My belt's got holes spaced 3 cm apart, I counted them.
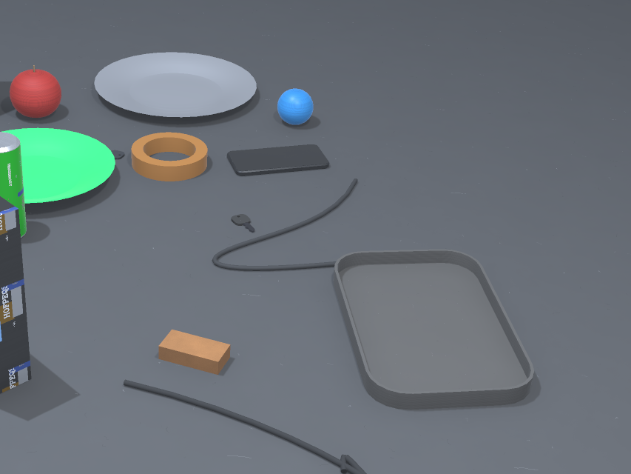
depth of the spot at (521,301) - 142.4 cm
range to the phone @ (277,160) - 168.9 cm
